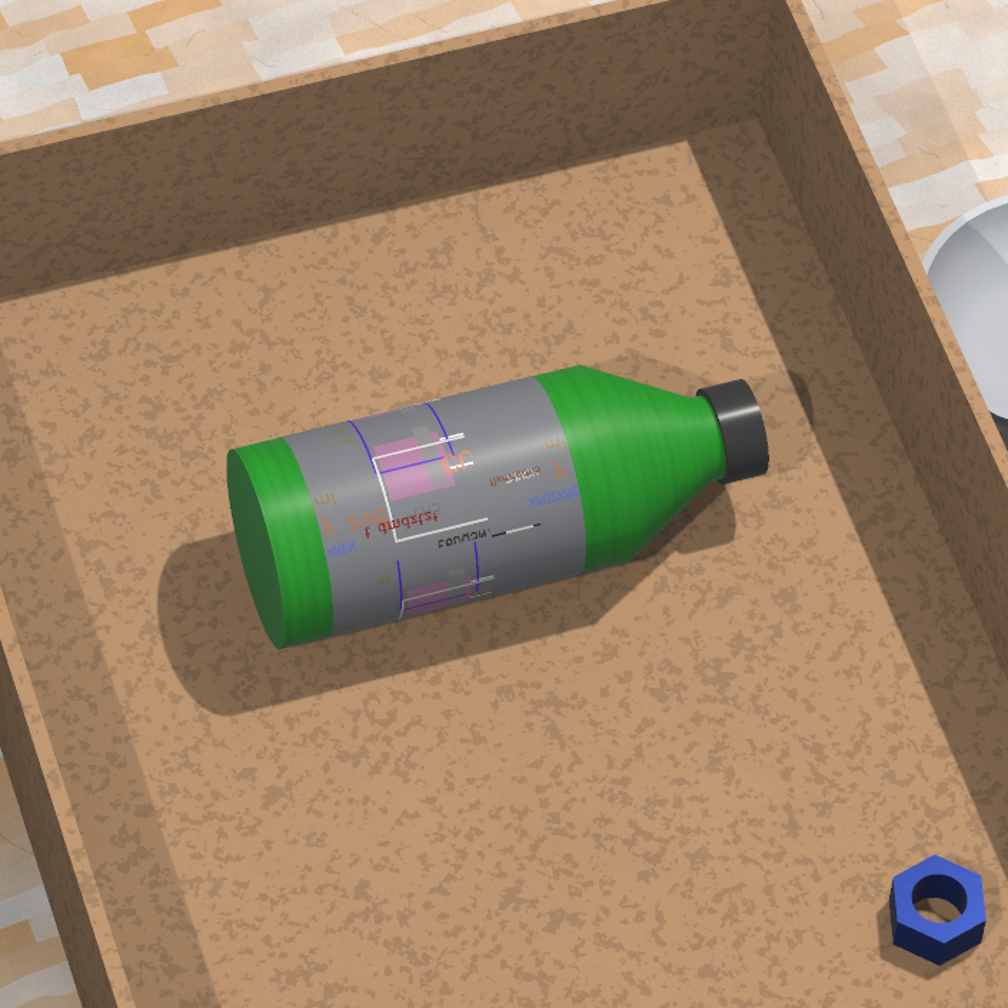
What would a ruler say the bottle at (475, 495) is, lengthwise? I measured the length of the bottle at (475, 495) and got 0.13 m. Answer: 0.13 m
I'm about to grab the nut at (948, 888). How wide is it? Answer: 0.02 m
